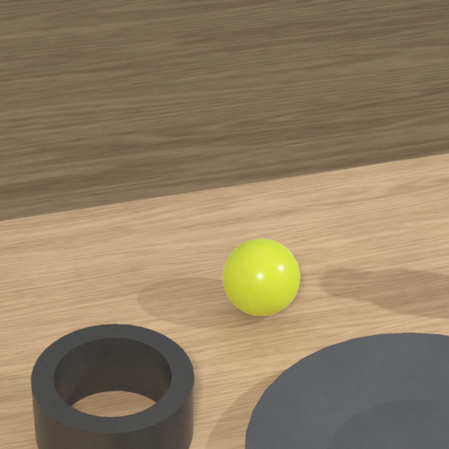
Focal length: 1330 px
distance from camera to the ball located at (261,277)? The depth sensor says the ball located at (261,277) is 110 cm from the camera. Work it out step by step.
Depth ≈ 110.0 cm (from the question)
So the depth is 110.0 cm.
